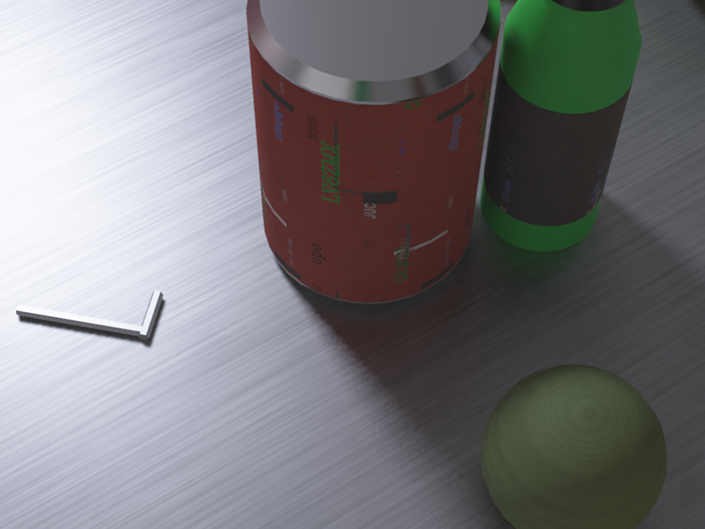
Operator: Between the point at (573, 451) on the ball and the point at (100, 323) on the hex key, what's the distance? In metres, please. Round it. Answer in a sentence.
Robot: A string stretched from the point at (573, 451) on the ball to the point at (100, 323) on the hex key would measure 0.17 m.
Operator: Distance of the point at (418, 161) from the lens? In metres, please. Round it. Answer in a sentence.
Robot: The point at (418, 161) is at a depth of 0.39 m.
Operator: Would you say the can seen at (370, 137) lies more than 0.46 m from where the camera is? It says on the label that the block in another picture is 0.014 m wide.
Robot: no
